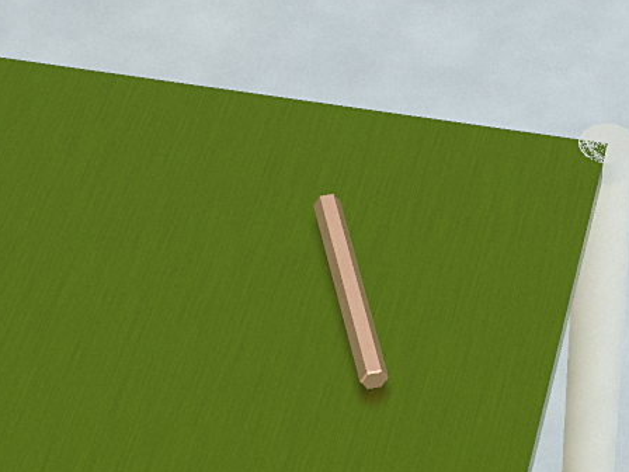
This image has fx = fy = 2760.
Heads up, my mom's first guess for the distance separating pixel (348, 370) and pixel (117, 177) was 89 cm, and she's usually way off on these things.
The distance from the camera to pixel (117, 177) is 96 cm.
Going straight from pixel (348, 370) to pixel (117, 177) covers 12 cm.
